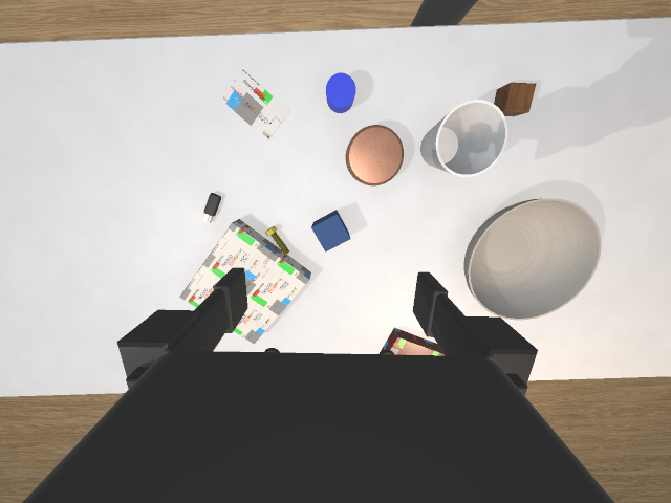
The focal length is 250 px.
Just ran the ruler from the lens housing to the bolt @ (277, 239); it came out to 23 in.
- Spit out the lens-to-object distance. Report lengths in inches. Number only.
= 23
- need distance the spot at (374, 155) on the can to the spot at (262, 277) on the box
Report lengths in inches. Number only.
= 14.2
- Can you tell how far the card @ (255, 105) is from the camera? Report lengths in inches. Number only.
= 20.2
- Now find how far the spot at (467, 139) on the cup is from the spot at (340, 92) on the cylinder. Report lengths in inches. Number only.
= 10.5
